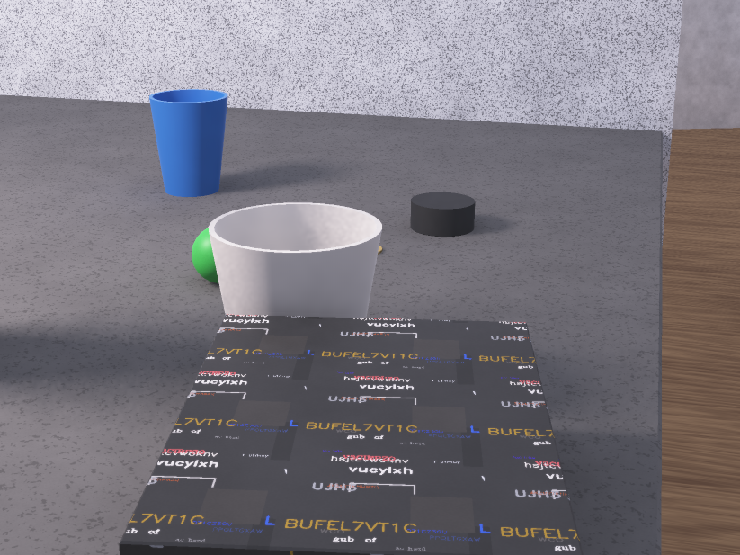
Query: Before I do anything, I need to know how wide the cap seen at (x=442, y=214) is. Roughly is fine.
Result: 5 cm.
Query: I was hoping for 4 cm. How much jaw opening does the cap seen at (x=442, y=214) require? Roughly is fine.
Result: 5 cm.
